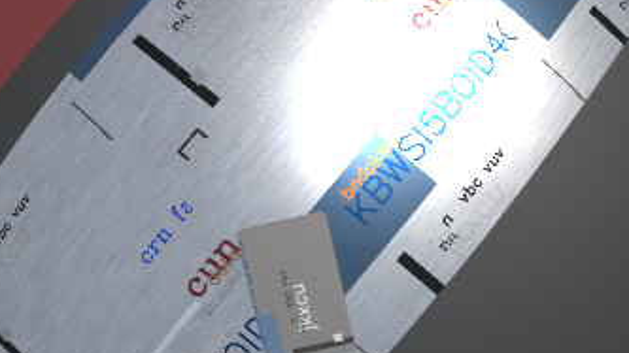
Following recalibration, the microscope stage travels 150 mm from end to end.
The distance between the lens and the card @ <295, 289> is 317 mm.
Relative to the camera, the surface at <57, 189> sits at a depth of 324 mm.
